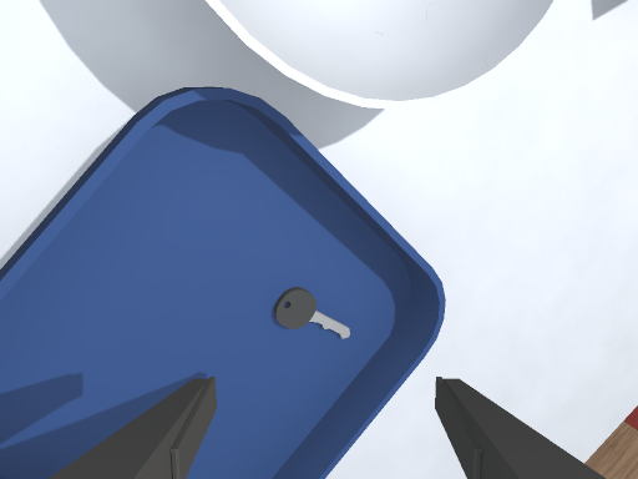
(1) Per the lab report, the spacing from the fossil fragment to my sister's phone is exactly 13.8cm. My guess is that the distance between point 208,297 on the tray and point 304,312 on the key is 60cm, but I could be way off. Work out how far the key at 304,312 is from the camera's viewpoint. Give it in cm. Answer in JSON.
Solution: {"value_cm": 23.8}
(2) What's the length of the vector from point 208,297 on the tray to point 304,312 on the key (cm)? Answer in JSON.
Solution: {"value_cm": 5.1}
